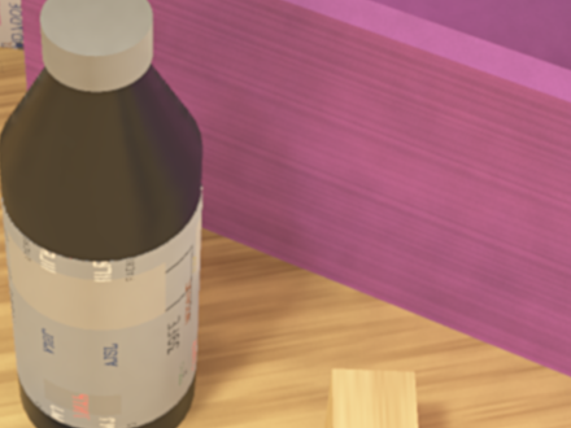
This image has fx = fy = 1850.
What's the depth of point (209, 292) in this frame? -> about 0.643 m
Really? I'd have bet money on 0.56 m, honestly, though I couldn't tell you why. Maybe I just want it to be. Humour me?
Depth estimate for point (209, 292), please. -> about 0.643 m
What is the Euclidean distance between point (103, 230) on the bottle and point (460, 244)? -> about 0.144 m
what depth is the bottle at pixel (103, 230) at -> about 0.511 m
